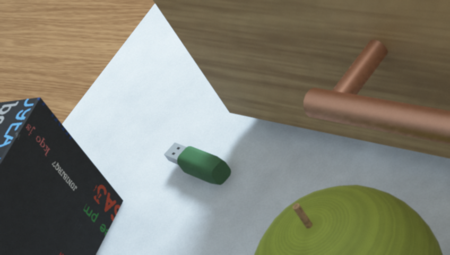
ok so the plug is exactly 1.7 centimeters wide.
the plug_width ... 1.7 centimeters.
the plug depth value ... 75.8 centimeters.
